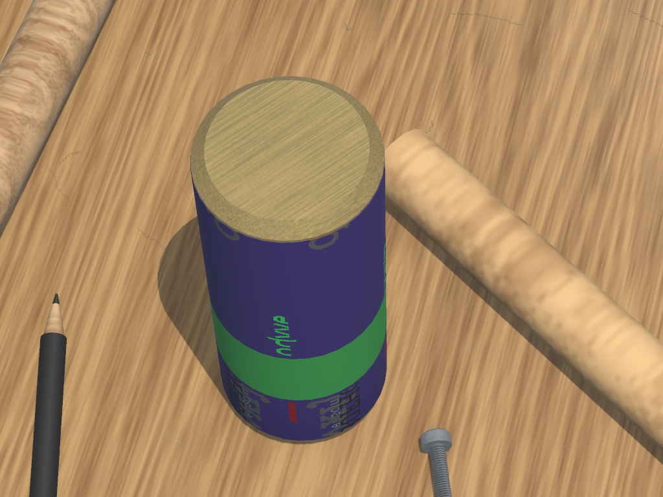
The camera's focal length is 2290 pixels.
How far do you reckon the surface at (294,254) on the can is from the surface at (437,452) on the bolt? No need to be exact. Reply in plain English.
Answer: Close to 5 inches.
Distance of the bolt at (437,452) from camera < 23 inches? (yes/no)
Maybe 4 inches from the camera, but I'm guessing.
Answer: no
